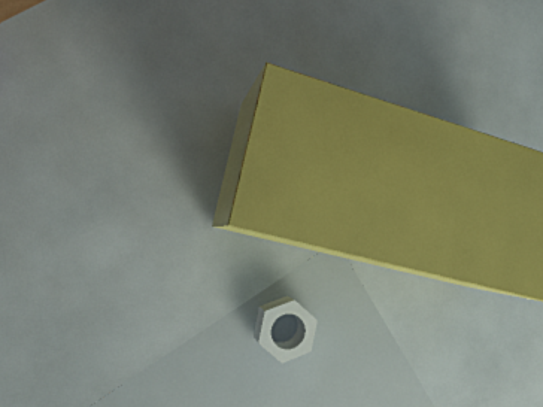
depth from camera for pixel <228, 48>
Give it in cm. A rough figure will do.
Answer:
~34 cm
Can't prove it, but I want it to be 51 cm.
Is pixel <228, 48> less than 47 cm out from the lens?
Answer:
yes
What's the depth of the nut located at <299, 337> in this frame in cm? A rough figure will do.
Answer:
~32 cm
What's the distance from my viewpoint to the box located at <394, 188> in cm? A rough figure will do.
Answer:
~26 cm
